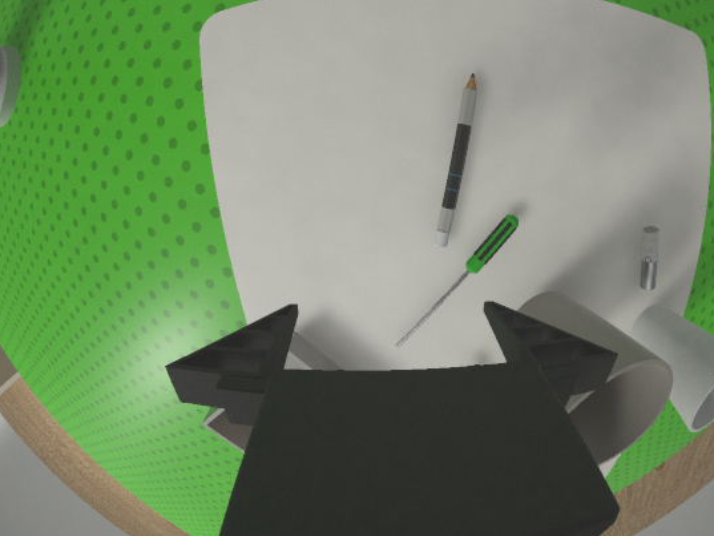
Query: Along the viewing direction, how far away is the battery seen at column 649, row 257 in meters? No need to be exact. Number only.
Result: 0.18
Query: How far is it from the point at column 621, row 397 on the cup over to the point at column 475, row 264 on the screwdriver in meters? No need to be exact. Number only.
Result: 0.14
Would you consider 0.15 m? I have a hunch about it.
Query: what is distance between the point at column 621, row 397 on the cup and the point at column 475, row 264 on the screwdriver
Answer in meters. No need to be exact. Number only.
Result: 0.14
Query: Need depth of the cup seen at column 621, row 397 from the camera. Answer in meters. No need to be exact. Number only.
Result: 0.16
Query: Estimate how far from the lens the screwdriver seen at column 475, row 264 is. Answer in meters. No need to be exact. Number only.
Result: 0.2
